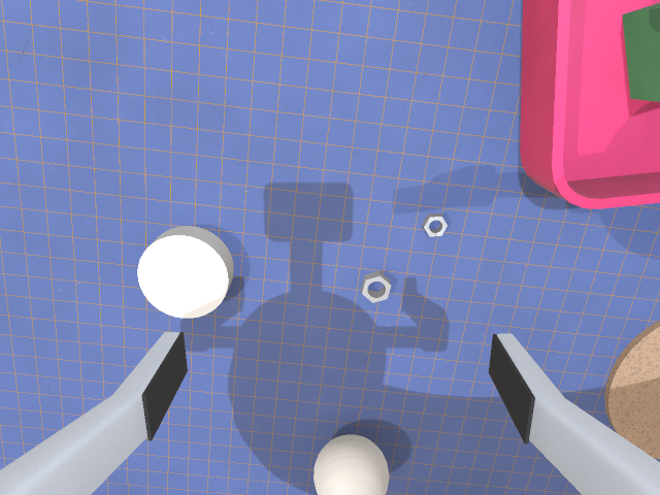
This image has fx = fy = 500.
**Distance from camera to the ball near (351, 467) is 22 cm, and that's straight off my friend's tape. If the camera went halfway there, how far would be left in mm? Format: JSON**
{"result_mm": 110}

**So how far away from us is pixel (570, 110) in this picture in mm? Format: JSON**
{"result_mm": 193}

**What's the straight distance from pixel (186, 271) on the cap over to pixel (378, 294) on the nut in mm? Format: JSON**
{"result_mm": 82}

